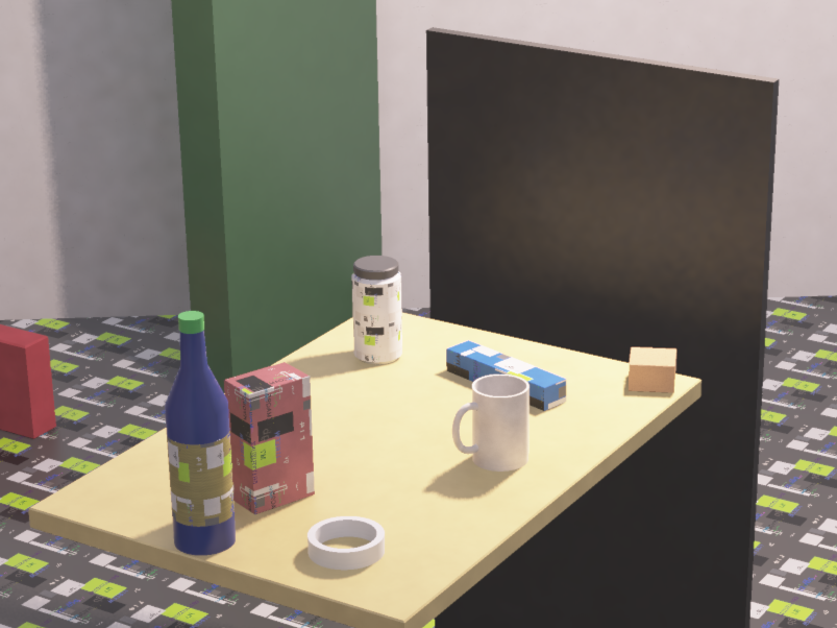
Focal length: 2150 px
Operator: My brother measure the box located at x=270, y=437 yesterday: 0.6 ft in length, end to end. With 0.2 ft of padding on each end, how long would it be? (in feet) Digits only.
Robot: 1
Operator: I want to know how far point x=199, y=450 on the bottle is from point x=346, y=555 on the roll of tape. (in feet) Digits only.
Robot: 0.7
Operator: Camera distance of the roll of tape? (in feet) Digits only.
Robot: 8.7
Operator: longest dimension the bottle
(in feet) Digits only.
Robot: 1
